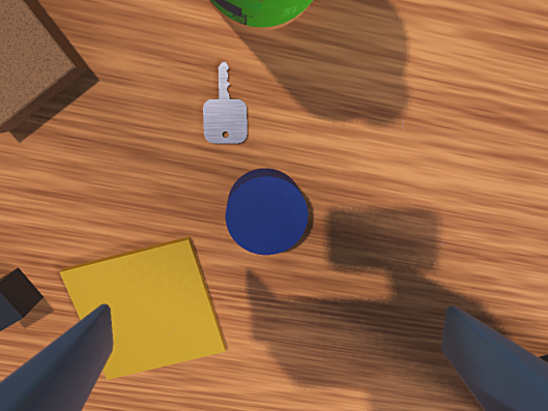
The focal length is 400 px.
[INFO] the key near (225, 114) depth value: 23.5 cm
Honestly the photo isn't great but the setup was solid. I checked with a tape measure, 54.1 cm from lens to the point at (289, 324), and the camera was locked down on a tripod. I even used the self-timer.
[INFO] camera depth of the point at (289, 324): 54.1 cm
